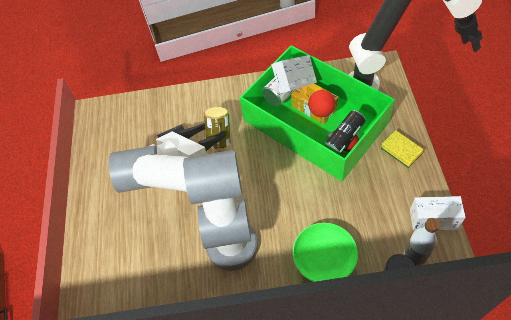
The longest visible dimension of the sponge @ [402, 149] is 106 millimeters.
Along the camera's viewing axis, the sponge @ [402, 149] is 1471 millimeters out.
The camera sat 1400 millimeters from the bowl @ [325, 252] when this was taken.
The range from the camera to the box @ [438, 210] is 1351 millimeters.
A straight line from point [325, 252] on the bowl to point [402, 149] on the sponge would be 407 millimeters long.
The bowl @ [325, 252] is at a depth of 1400 millimeters.
